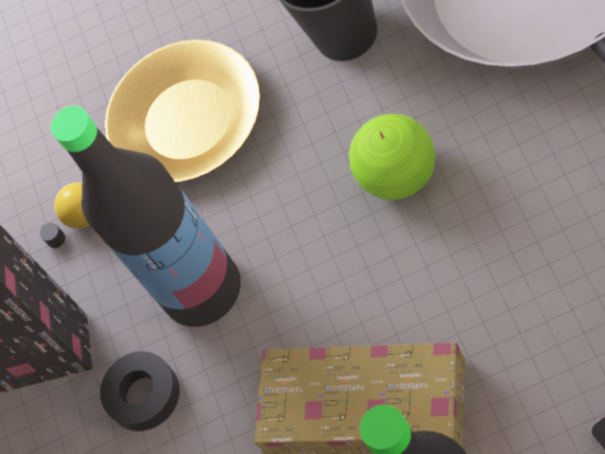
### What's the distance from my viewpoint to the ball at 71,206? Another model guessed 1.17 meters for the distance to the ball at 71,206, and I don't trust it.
Its depth is about 1.55 meters.

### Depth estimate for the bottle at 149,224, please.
1.34 meters, roughly.

